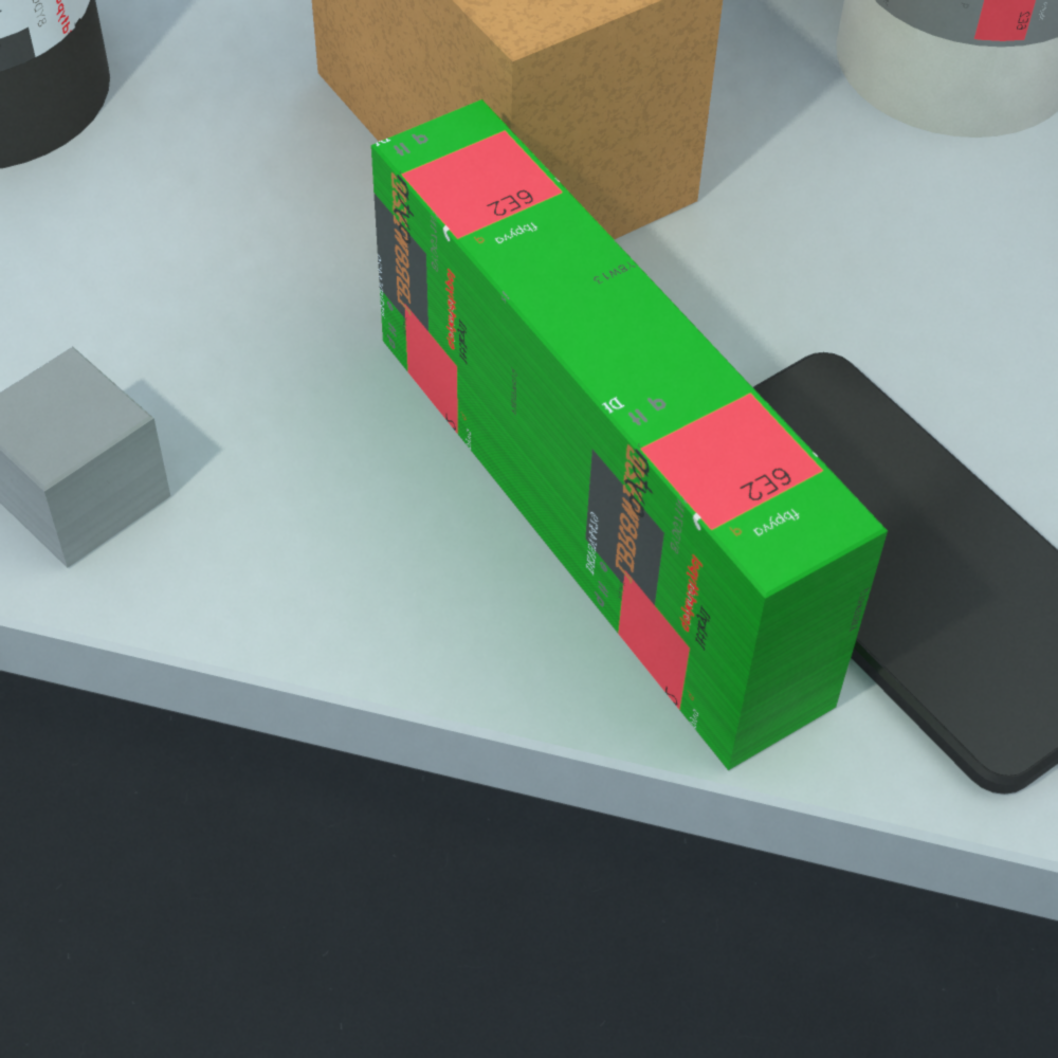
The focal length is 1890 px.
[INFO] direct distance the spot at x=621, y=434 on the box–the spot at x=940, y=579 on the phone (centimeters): 12.2
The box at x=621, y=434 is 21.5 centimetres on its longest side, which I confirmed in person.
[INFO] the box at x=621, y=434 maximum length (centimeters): 21.5
